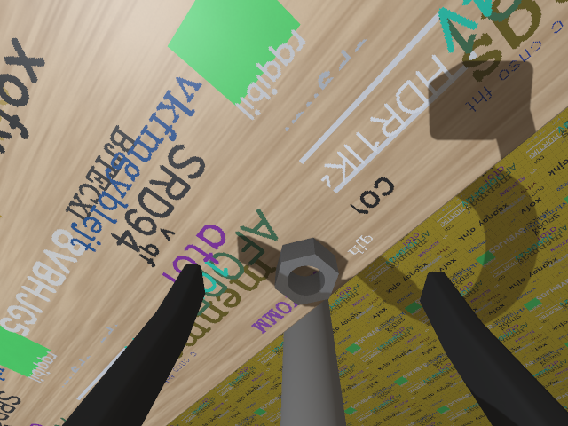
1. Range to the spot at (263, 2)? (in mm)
Measured from the camera, the spot at (263, 2) is 126mm away.
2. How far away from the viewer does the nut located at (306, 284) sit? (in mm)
The distance from the camera to the nut located at (306, 284) is 183mm.
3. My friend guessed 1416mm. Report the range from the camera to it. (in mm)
The distance from the camera to the nut located at (306, 284) is 183mm.
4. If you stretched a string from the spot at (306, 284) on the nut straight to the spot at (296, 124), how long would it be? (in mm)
Straight-line distance, the spot at (306, 284) on the nut to the spot at (296, 124): 92mm.
